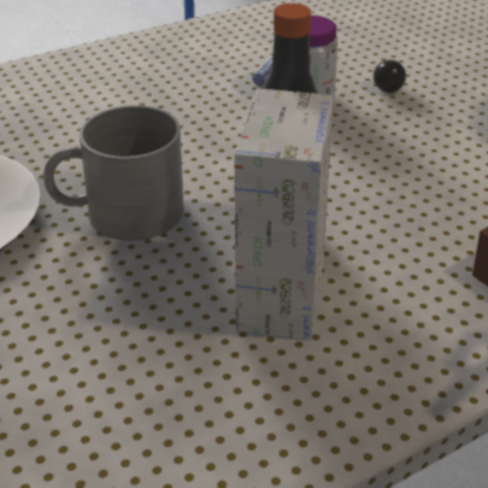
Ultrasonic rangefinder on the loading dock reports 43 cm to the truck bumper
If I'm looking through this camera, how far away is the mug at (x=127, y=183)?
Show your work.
True size ≈ 12.5 cm
Edge pixels: (43, 177), (180, 170)
Size in pixels = √((180 - 43)² + (177 - 170)²) = 137 px
Focal length ≈ 900 px
Depth = focal length × true size / size in pixels = 900 × 12.5 / 137 = 82.1 cm
